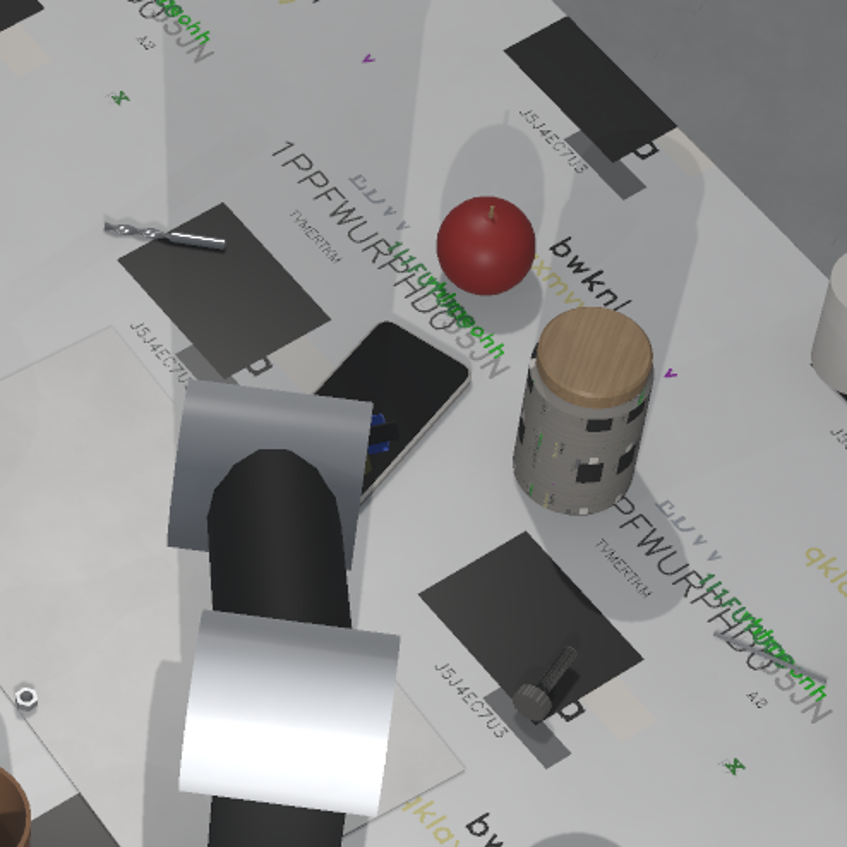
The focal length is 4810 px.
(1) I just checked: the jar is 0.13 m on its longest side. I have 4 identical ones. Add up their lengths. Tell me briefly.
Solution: That comes to 0.52 m.
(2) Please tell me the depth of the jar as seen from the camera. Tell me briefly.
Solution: Seen from the camera, the jar lies at a depth of 2.8 m.
